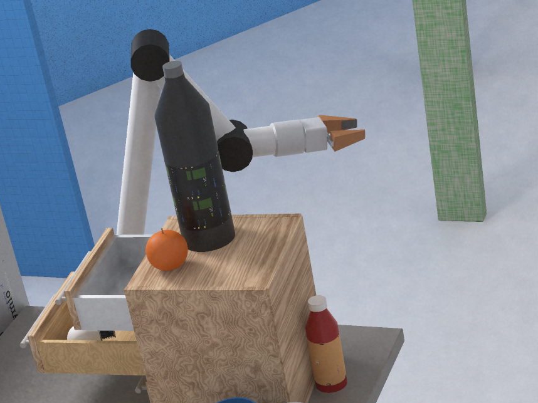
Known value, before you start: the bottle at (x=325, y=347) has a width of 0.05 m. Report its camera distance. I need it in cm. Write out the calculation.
Real size ≈ 5.0 cm (as stated)
Endpoints: (308, 346), (340, 341)
Size in the image = √((340 − 308)² + (346 − 341)²) = 32 px
Focal length ≈ 1420 px
Depth = focal length × real size / size in the image = 1420 × 5.0 / 32 = 221.9 cm
